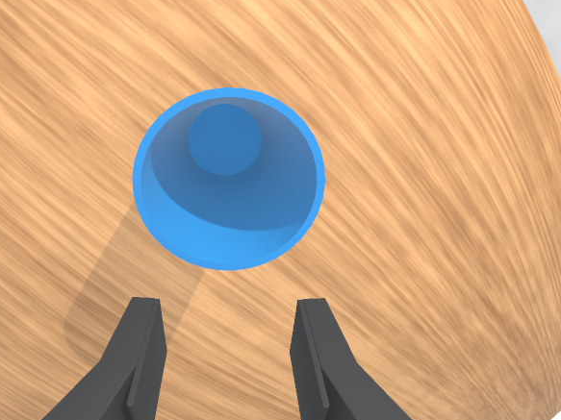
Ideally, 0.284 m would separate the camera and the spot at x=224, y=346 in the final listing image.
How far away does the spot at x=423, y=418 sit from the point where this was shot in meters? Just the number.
0.356
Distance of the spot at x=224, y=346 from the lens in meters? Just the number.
0.251
